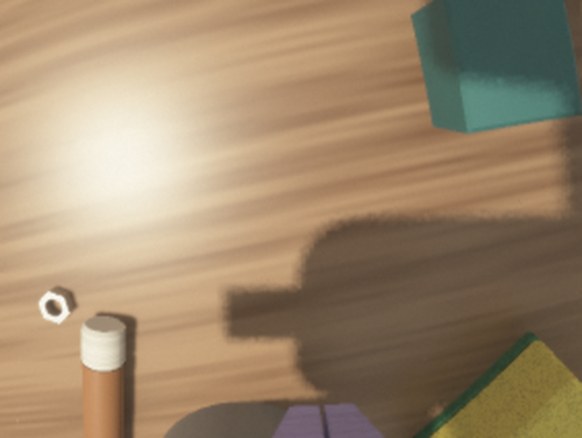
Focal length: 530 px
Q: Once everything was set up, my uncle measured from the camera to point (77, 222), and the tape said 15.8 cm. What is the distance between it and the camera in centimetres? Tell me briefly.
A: 15.8 cm, as you mentioned.
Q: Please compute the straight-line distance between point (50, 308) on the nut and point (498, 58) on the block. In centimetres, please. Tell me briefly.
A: Straight line: 15.2 cm.
